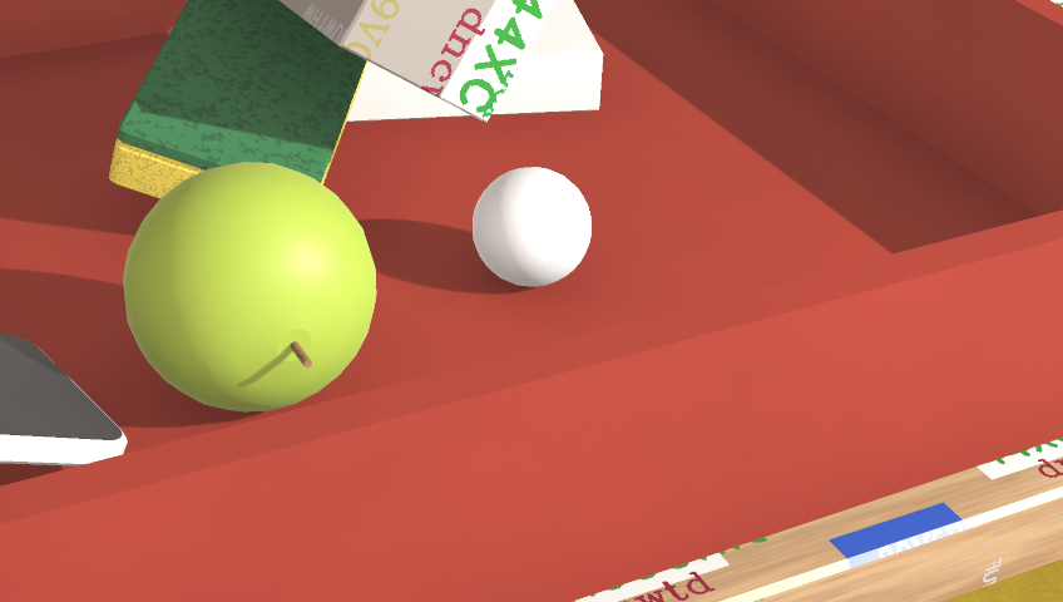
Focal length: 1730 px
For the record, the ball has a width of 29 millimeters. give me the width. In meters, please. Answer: 0.029m wide.
